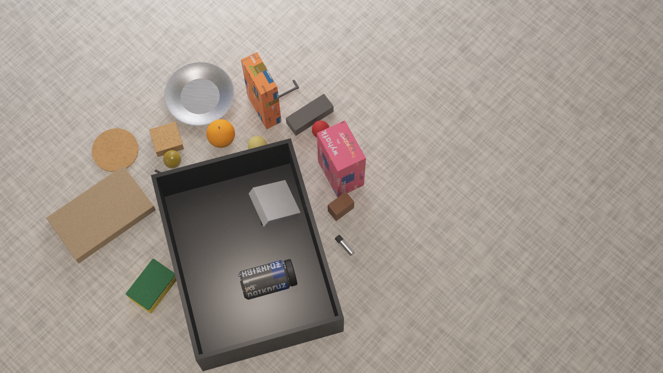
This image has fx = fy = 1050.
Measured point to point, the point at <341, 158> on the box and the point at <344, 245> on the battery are 0.2 meters apart.
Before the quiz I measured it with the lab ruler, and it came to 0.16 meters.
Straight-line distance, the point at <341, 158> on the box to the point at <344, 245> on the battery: 0.16 meters.
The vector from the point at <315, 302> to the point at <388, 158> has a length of 0.28 meters.
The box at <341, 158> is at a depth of 1.68 meters.
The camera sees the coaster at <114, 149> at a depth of 1.82 meters.
